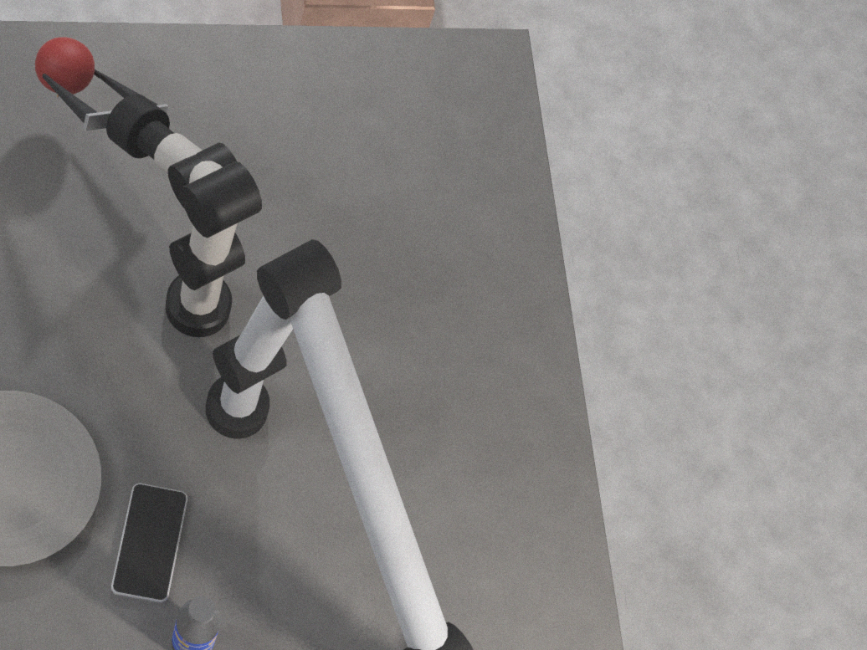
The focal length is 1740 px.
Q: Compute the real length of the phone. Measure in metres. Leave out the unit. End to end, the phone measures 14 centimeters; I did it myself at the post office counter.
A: 0.14
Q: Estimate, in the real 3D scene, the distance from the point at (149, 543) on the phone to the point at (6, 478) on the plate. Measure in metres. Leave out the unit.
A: 0.19
